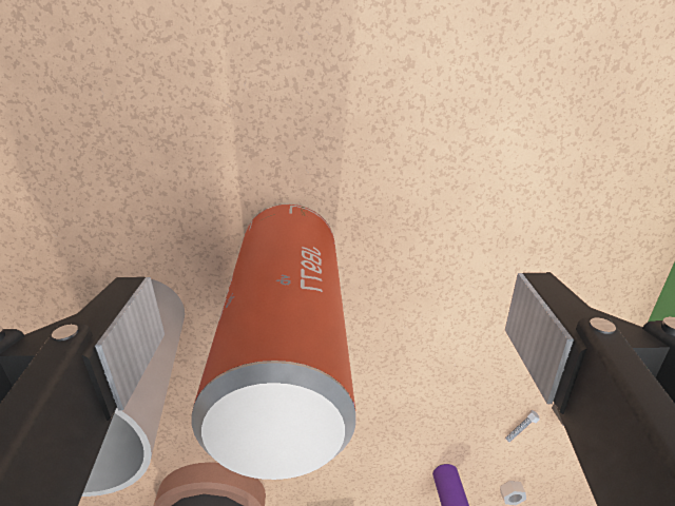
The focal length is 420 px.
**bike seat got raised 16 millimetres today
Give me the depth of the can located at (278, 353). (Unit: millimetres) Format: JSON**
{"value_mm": 128}

